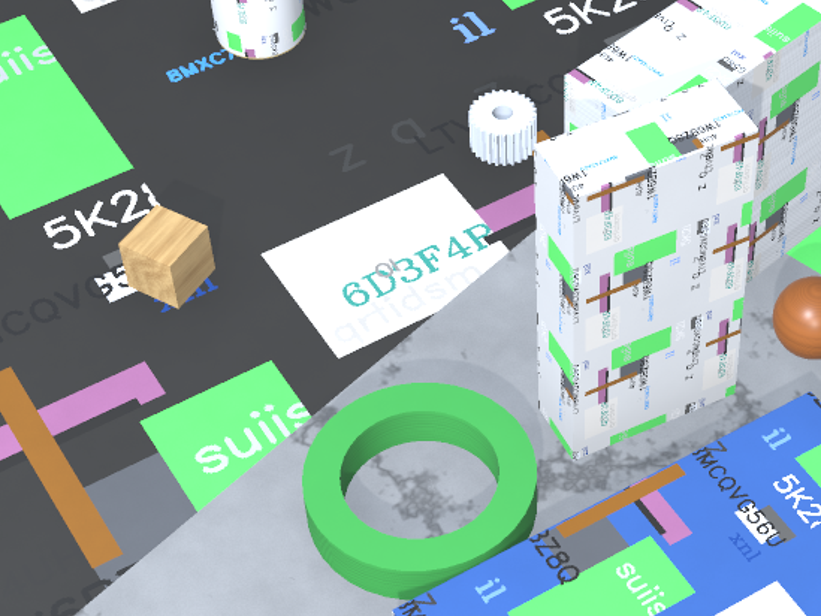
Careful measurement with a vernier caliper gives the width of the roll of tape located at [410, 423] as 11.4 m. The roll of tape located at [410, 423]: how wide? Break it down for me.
11.4 m can't be right, so I'll go by the picture.
Depth ~ 97.9 cm
Edges: (311, 537), (520, 428)
Span in the image = sqrt((520 - 311)**2 + (537 - 428)**2) = 236 px
Focal length ~ 2060 px
Actual span = depth * span in the image / focal length = 97.9 * 236 / 2060 = 11.2 cm
